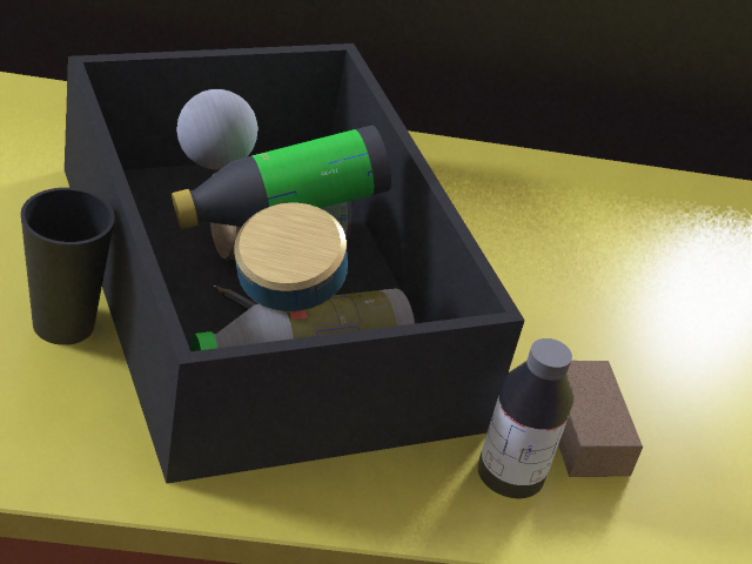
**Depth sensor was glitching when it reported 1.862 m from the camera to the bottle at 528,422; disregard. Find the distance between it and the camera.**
1.028 m

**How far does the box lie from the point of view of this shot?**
1.104 m

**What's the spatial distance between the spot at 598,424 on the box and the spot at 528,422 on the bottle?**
0.099 m

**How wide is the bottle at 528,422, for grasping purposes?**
0.051 m

